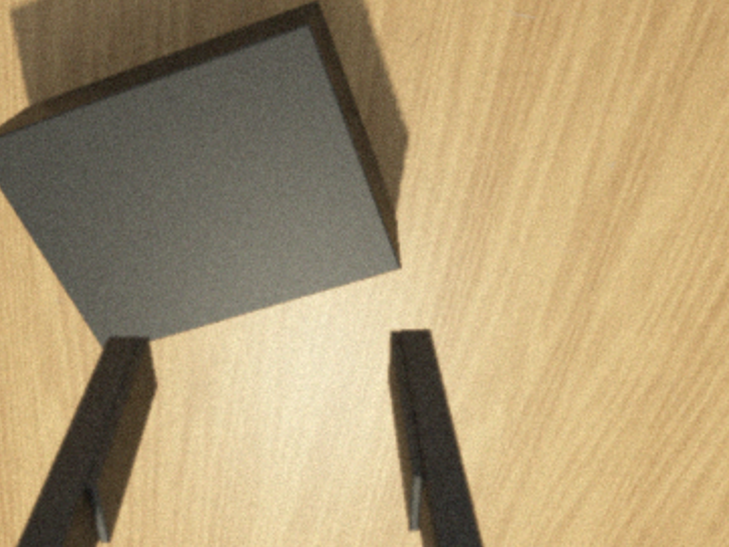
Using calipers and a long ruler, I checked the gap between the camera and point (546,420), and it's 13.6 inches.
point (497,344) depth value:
12.6 inches
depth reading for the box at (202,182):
9.1 inches
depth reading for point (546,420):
13.6 inches
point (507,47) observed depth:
9.8 inches
